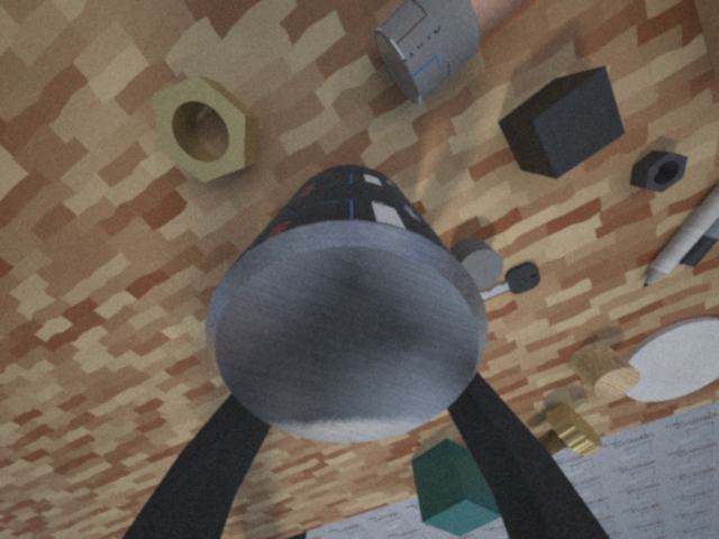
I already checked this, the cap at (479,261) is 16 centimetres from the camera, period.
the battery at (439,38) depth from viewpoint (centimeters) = 10
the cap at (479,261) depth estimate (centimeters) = 16
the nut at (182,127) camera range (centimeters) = 13
